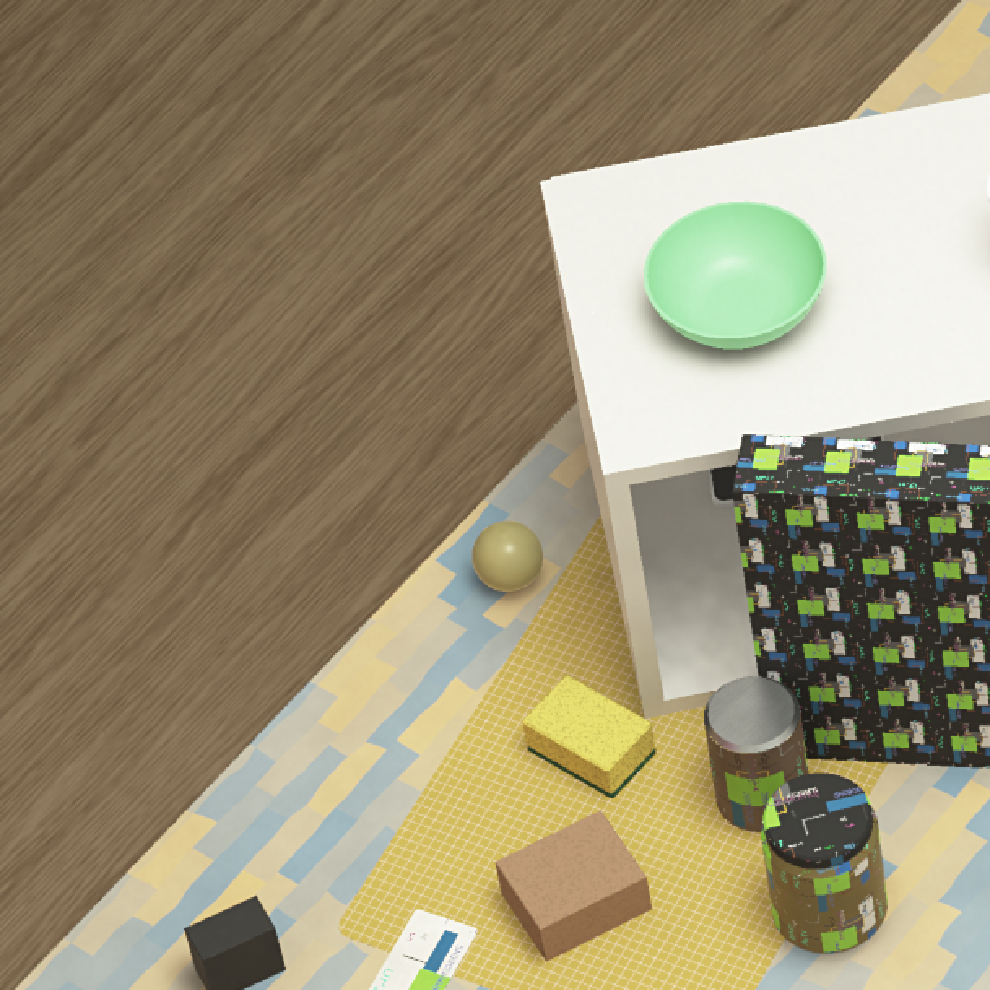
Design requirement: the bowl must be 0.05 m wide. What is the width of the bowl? Approximately 0.14 m
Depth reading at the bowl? Approximately 4.53 m
